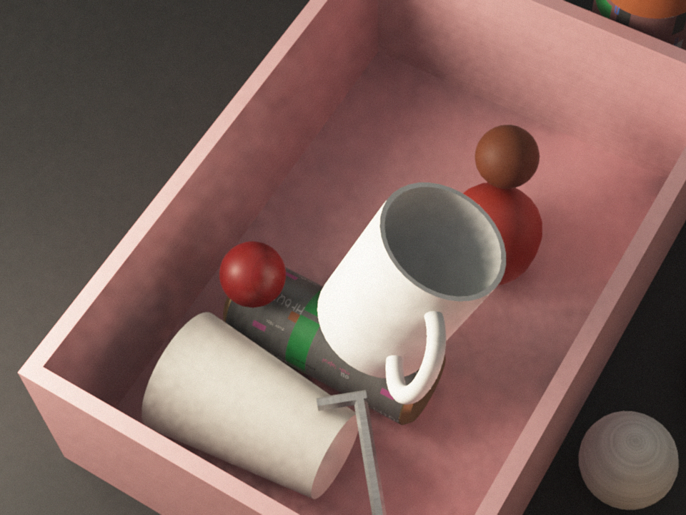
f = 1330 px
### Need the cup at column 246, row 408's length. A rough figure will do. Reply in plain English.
Along its longest axis, the cup at column 246, row 408 measures 0.12 m.

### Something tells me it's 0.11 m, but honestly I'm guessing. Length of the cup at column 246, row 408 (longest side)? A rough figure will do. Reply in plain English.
The true length of the cup at column 246, row 408, not its pixel size, is 0.12 m.

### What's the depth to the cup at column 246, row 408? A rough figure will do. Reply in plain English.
The range from the camera to the cup at column 246, row 408 is 0.76 m.

